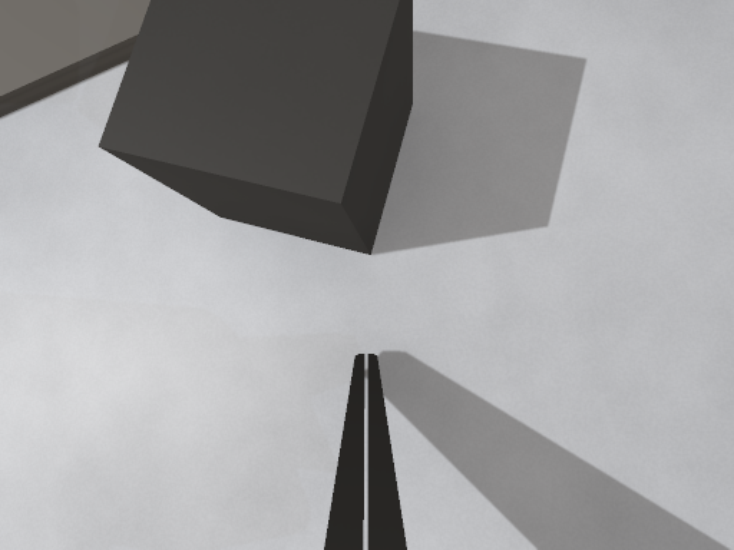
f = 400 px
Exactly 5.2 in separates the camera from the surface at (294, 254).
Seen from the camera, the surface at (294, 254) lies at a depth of 5.2 in.
